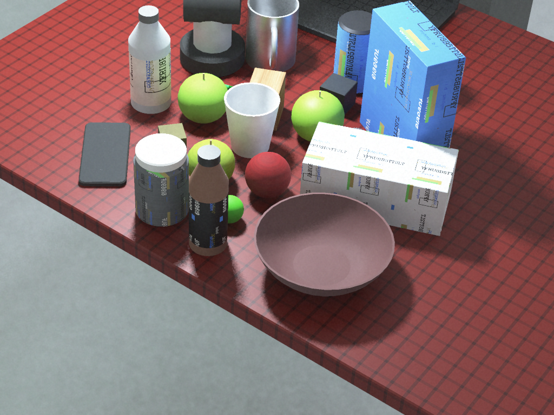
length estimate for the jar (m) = 0.13
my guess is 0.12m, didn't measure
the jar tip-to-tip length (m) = 0.13
